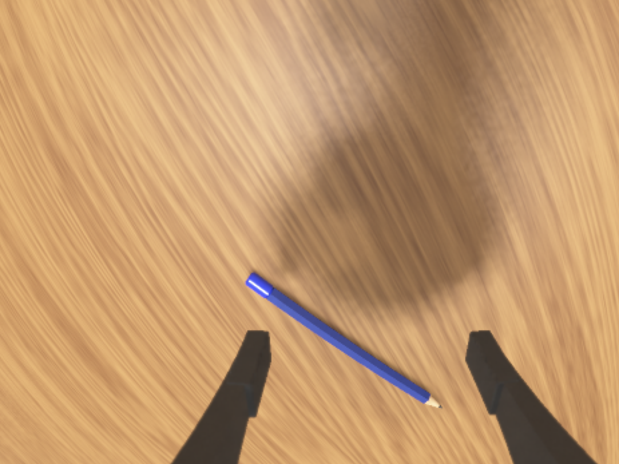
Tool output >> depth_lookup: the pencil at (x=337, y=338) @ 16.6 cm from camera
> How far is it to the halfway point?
8.3 cm
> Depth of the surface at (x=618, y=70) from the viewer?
About 11 cm
